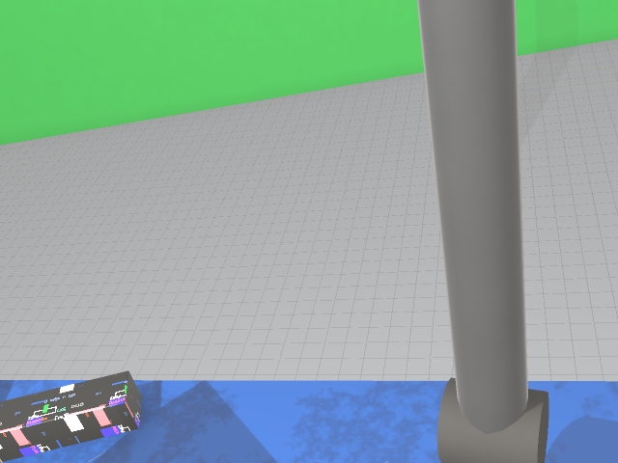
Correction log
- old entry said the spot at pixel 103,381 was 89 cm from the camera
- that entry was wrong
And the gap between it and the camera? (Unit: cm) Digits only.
73.4
